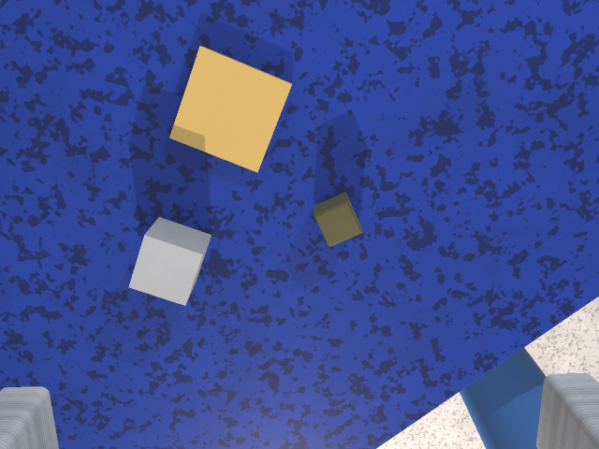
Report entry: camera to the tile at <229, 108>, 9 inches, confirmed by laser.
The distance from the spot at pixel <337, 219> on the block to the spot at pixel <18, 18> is 6 inches.
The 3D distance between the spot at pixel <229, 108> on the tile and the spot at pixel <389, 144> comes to 3 inches.
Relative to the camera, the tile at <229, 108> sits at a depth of 9 inches.
